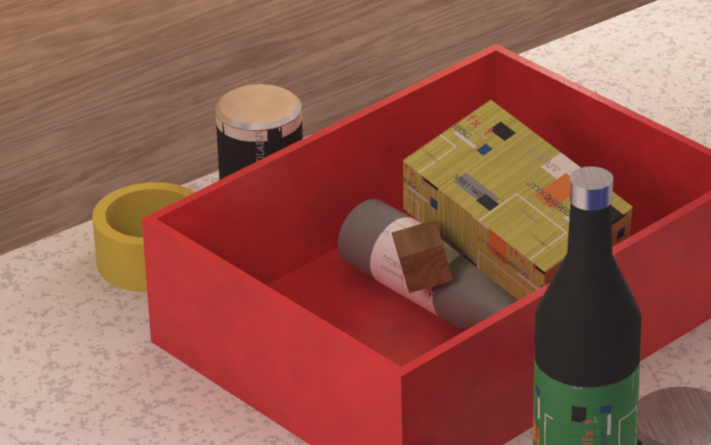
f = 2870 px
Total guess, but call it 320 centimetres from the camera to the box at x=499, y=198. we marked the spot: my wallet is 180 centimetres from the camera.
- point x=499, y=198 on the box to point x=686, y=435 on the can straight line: 25 centimetres
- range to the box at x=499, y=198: 229 centimetres
